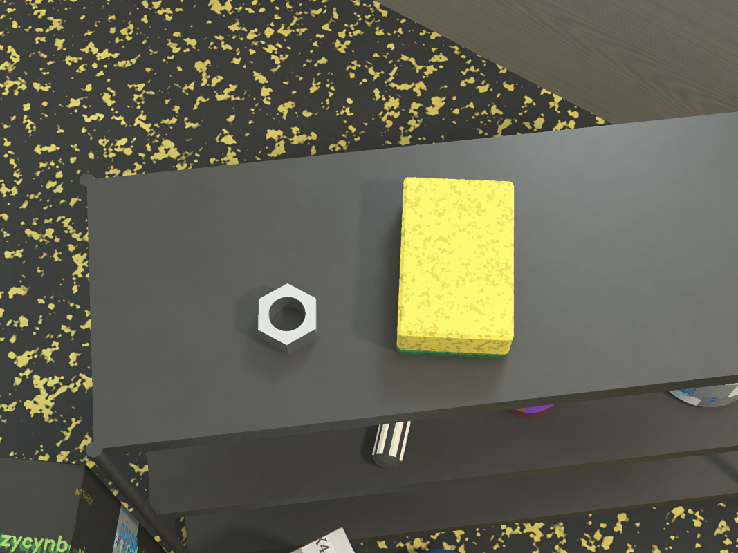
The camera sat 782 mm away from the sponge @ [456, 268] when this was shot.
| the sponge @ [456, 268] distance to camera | 782 mm |
